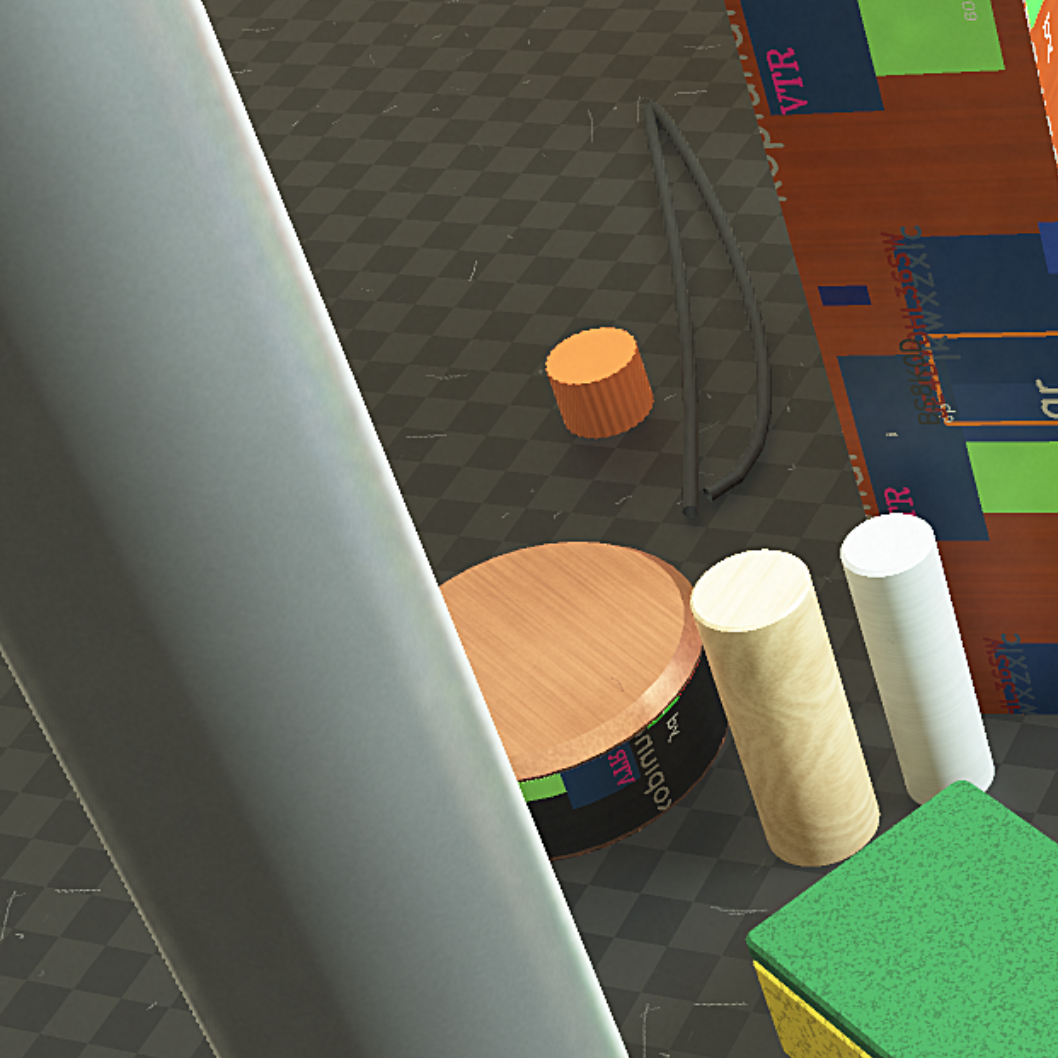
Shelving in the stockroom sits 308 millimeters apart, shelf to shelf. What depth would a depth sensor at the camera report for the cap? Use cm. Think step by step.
Real span ~ 2.5 cm
Opposite edges: (555, 397), (642, 368)
Span in pixels = sqrt((642 - 555)**2 + (397 - 368)**2) = 92 px
Focal length ~ 3090 px
Distance = focal length * real span / span in pixels = 3090 * 2.5 / 92 = 84.0 cm
